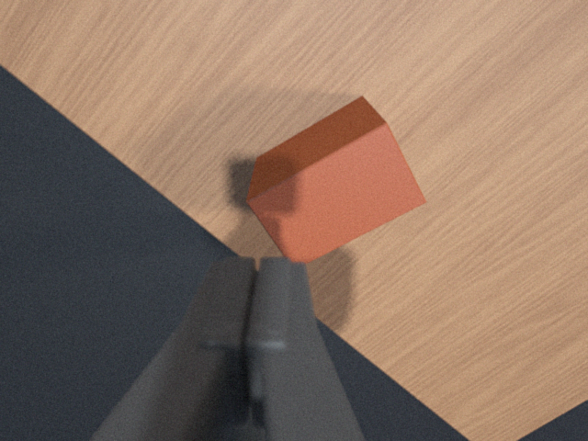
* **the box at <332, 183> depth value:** 0.212 m
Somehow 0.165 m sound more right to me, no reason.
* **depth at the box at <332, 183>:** 0.212 m
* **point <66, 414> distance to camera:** 1.315 m
